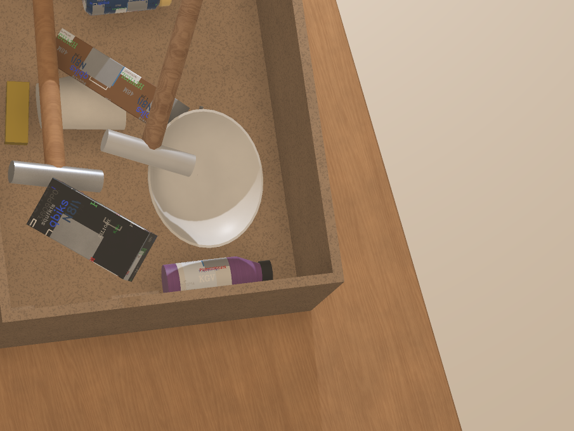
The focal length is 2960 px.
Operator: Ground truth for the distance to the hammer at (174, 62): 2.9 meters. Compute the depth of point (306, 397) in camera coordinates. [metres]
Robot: 3 meters
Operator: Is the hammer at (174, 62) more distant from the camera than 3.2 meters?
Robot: no
